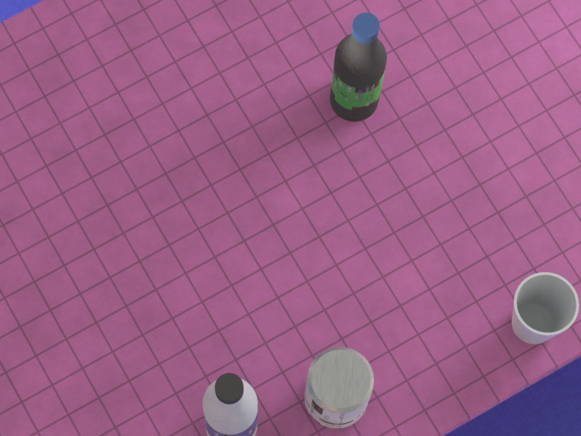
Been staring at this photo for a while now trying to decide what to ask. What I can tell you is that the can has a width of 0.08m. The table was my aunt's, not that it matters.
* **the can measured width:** 0.08m.
